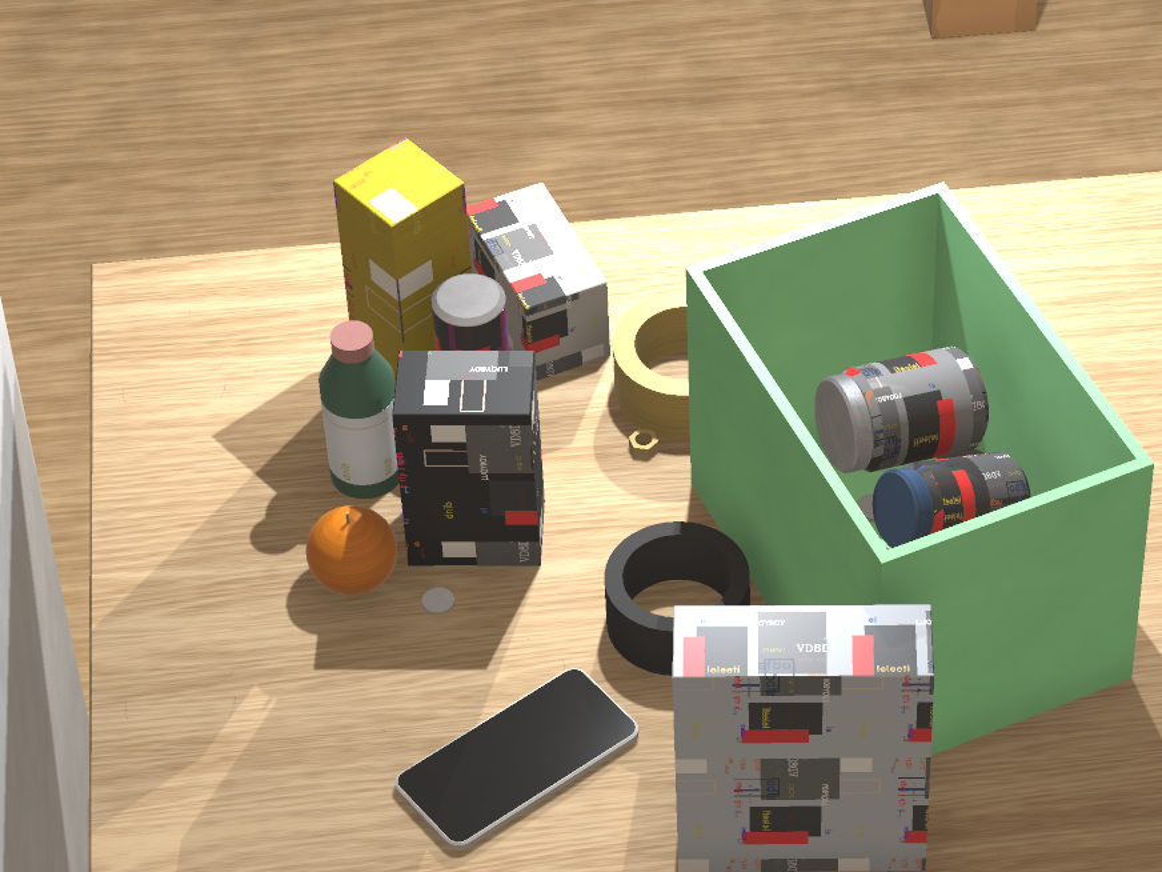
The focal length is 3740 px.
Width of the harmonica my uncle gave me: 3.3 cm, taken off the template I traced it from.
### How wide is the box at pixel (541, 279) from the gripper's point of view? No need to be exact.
7 cm

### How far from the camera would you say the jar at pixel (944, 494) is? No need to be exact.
254 cm

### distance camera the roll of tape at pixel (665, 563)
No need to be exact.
265 cm

